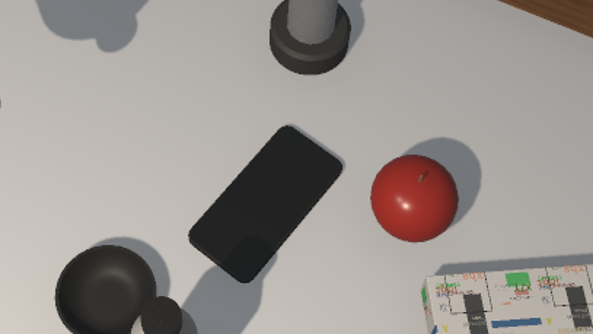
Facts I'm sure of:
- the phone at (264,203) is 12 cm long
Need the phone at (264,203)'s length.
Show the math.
True size = 12.0 cm (your figure)
No estimate is needed, so the answer is 12.0 cm.
